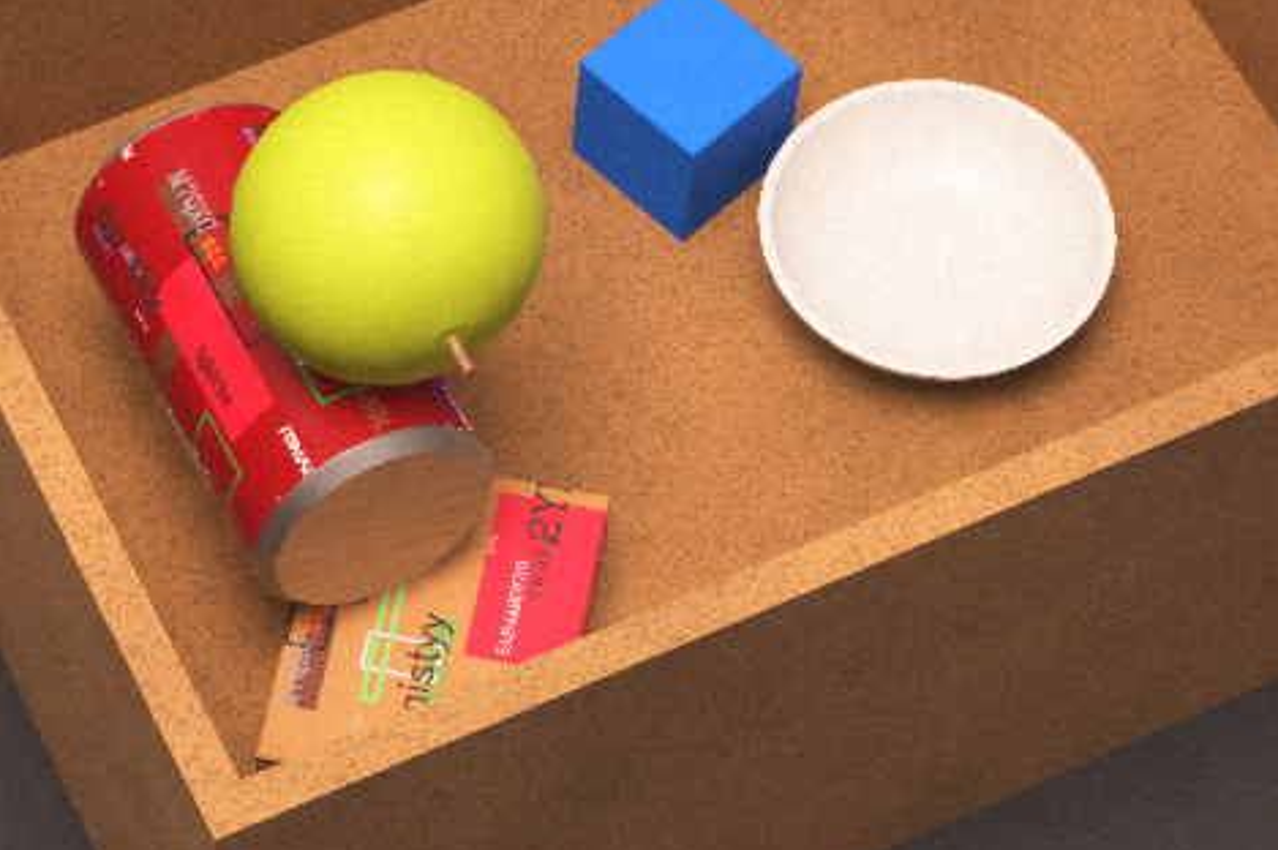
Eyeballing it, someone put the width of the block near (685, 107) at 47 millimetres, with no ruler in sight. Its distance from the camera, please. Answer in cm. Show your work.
True size: about 5.9 cm
Edge pixels: (608, 42), (764, 173)
Size in pixels = sqrt((764 - 608)^2 + (173 - 42)^2) = 204 px
Focal length: about 4140 px
Depth = focal length * true size / size in pixels = 4140 * 5.9 / 204 = 119.7 cm
